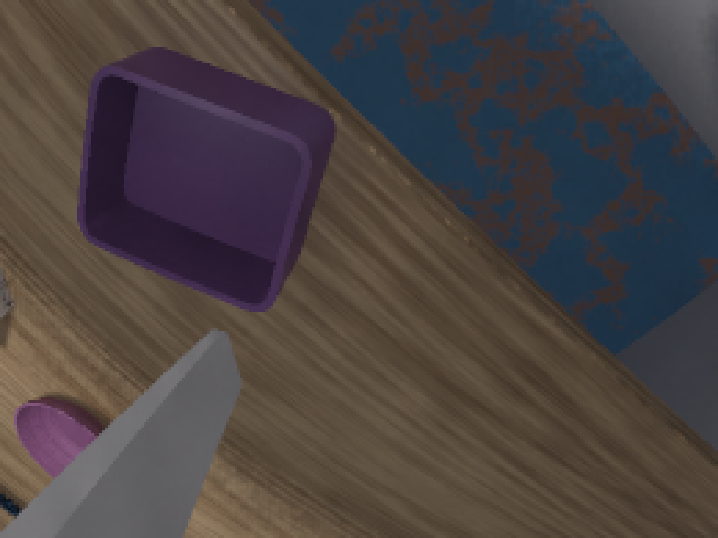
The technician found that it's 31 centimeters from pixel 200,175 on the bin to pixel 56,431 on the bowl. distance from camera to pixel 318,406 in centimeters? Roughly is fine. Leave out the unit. 42
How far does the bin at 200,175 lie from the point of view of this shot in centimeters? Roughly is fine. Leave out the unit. 34
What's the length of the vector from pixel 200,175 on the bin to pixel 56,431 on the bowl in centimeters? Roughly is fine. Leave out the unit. 31
